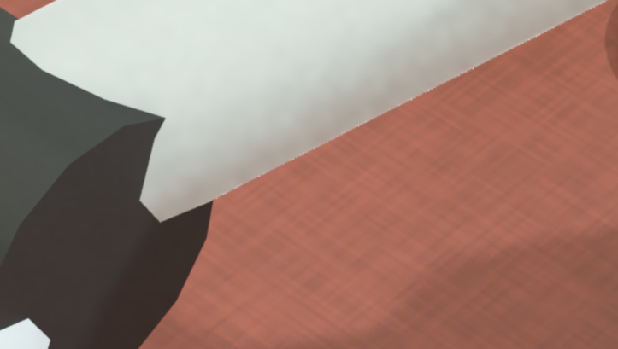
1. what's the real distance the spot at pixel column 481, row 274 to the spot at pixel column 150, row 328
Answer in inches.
9.4
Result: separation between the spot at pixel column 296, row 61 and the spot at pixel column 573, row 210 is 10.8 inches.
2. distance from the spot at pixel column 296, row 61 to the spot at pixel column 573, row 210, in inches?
10.8
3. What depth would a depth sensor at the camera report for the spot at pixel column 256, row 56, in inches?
23.3
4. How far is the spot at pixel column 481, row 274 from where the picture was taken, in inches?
32.8
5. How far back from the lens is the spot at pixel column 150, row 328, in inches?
24.8
